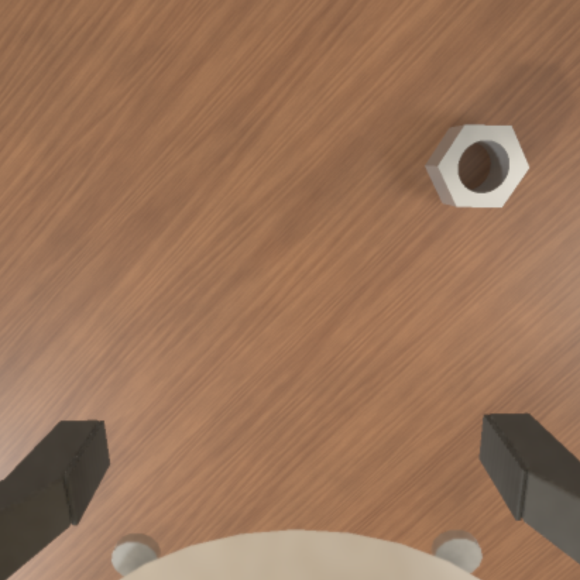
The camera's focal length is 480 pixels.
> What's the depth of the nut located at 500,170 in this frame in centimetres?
20.1 centimetres
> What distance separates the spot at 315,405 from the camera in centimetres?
23.6 centimetres
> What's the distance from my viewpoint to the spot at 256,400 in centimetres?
23.4 centimetres
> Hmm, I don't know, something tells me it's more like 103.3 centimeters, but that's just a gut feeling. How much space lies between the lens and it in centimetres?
23.4 centimetres
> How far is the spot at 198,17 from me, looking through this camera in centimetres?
18.9 centimetres
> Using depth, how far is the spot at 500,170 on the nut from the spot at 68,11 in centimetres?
18.7 centimetres
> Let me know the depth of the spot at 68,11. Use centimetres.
18.6 centimetres
